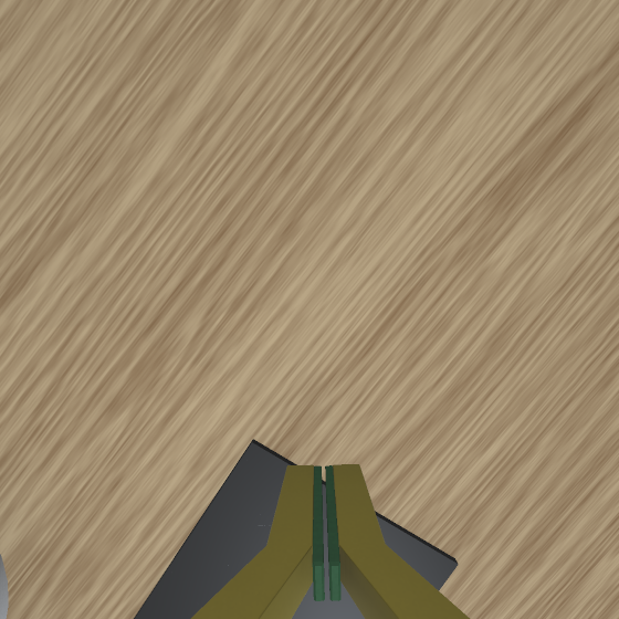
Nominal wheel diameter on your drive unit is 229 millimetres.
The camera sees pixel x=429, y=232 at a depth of 119 millimetres.
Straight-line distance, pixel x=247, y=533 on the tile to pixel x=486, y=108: 175 millimetres.
